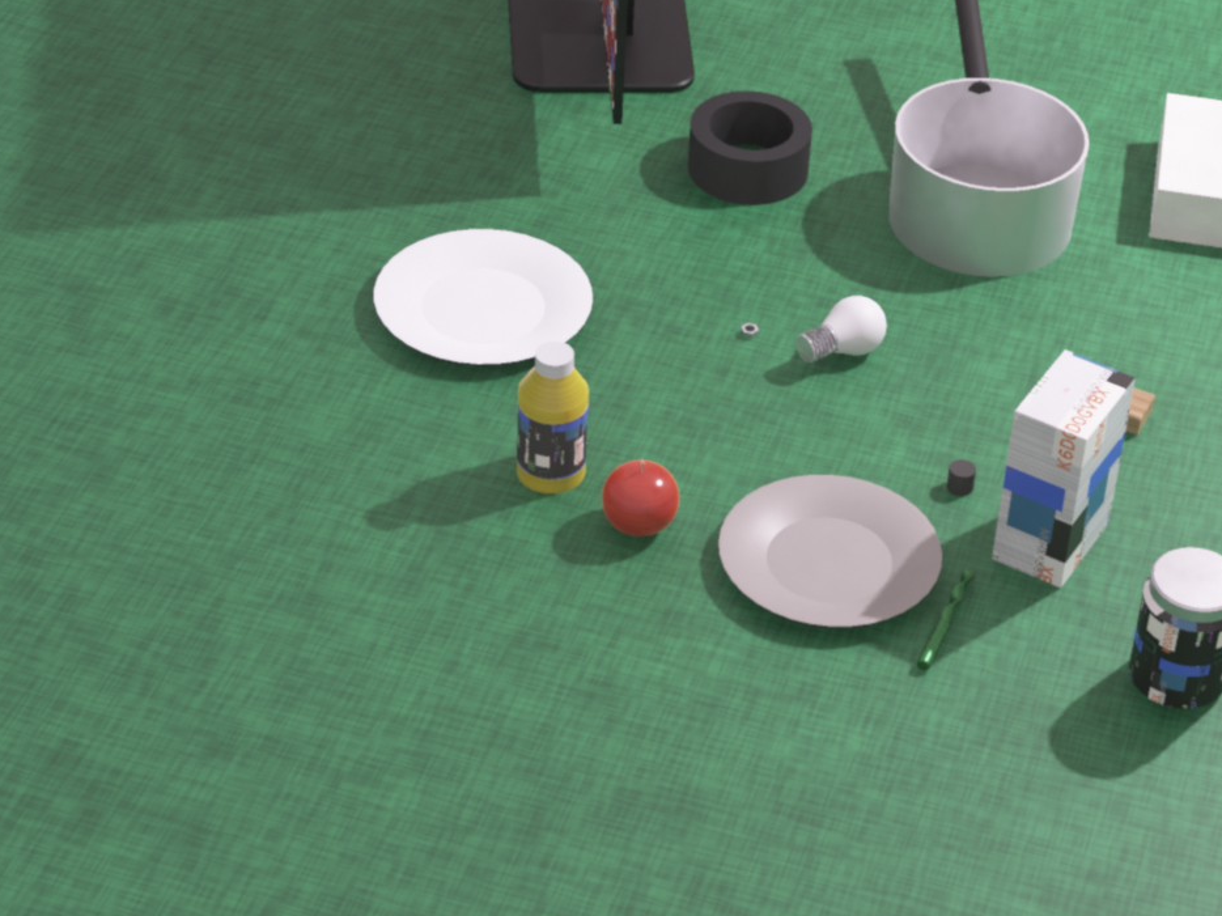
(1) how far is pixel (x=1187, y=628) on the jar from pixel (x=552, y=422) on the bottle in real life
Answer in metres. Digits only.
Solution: 0.52
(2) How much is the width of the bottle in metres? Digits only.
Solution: 0.05
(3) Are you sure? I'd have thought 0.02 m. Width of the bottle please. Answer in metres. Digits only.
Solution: 0.05
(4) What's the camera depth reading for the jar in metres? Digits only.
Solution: 2.36
